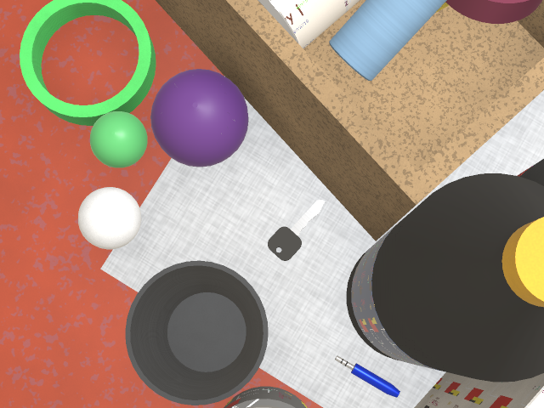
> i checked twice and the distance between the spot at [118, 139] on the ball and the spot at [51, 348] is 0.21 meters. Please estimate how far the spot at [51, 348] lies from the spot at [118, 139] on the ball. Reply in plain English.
Straight-line distance, the spot at [118, 139] on the ball to the spot at [51, 348]: 0.21 meters.
